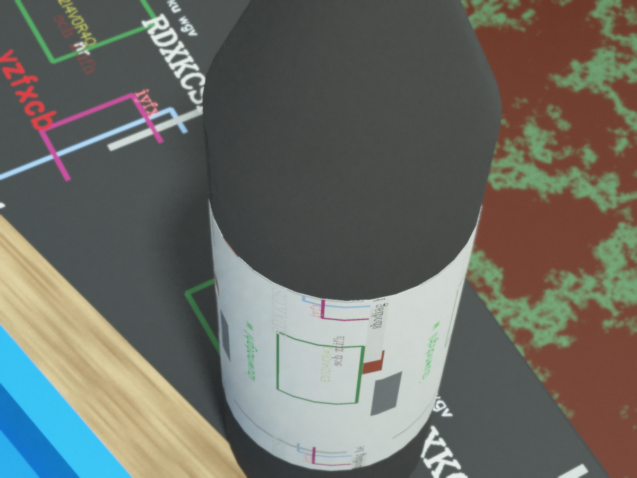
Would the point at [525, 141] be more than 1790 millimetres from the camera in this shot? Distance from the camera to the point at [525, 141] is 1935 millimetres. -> yes
